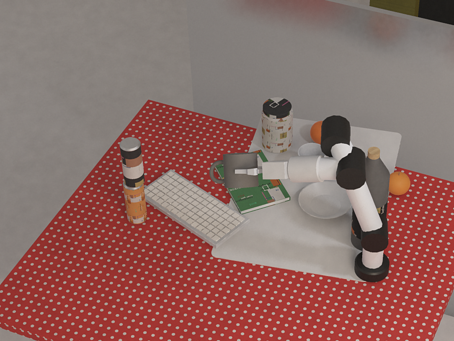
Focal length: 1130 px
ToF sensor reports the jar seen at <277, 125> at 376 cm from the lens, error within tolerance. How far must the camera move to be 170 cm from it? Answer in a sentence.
That comes to 206 cm.
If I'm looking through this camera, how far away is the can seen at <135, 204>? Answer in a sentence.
The camera is 355 cm from the can seen at <135, 204>.
